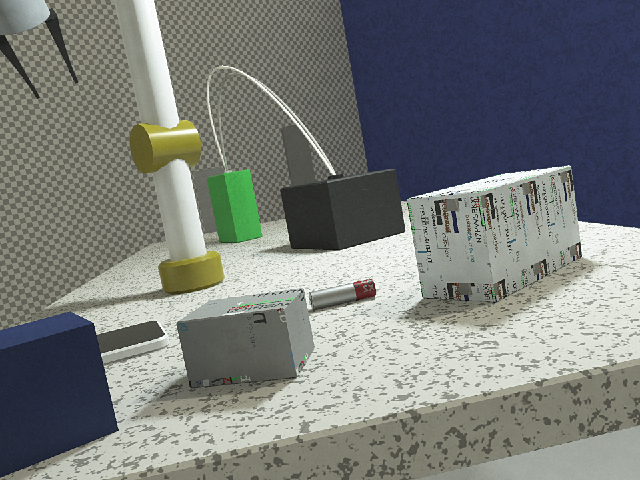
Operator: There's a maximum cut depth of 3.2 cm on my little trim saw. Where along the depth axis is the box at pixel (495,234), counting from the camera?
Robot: Somewhere near 36.5 cm.
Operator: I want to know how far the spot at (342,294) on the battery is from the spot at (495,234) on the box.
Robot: Approximately 12.3 cm.
